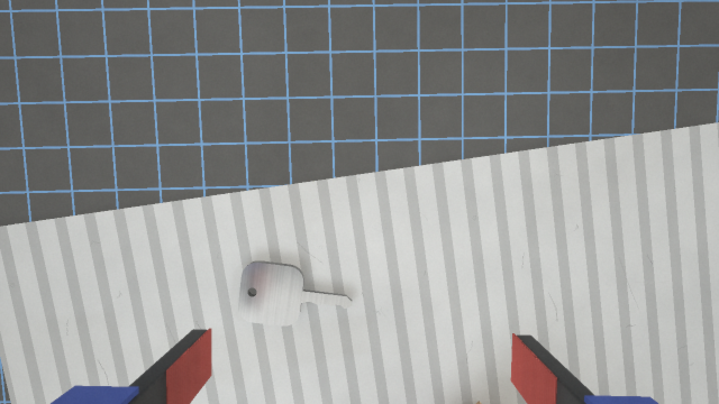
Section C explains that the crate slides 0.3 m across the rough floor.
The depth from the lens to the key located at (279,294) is 0.19 m.
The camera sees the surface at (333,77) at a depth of 0.18 m.
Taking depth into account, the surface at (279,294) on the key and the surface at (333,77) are 0.1 m apart.
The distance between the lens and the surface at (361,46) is 0.18 m.
